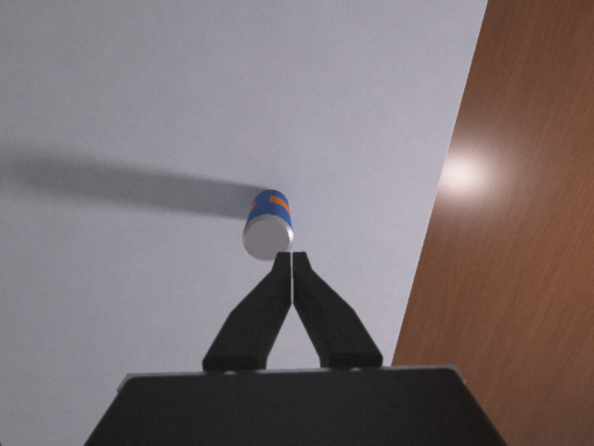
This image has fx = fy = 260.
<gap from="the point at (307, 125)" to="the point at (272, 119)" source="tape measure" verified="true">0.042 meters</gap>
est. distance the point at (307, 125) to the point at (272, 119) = 0.042 meters.
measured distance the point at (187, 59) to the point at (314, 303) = 0.307 meters.
